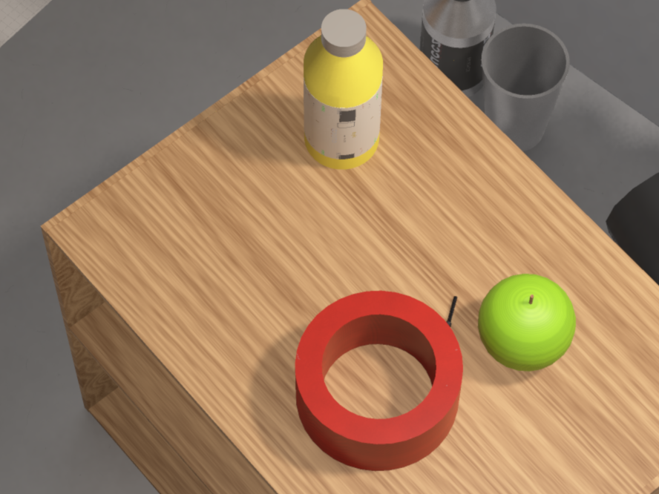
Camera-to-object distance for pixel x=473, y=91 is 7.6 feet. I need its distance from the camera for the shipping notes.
7.6 feet.
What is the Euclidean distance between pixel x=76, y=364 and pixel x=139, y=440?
0.4 feet.
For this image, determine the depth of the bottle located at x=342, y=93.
5.7 feet.
